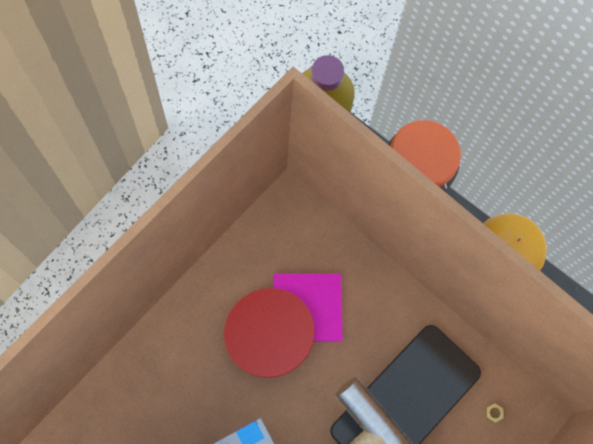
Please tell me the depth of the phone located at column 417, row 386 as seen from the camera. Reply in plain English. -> That's 85.9 cm.
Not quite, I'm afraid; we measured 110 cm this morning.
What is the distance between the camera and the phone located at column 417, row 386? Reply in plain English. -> 110 cm.
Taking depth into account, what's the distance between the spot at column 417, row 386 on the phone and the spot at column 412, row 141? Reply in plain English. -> Straight line: 31.1 cm.
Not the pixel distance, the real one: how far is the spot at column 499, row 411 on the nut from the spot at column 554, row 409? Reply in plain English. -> It comes to 7.4 cm.
